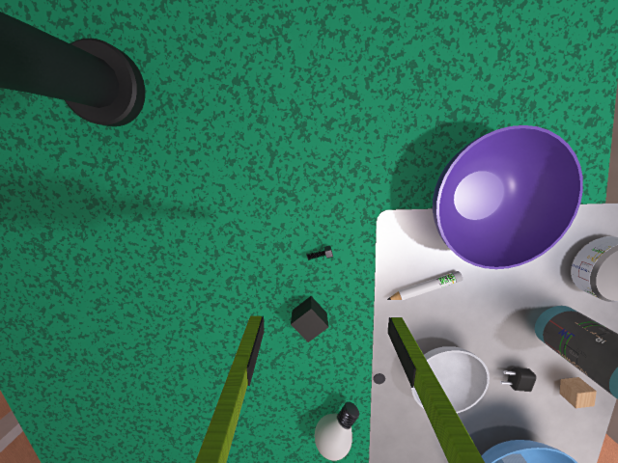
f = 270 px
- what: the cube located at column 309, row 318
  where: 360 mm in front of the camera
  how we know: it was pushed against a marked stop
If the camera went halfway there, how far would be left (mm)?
180
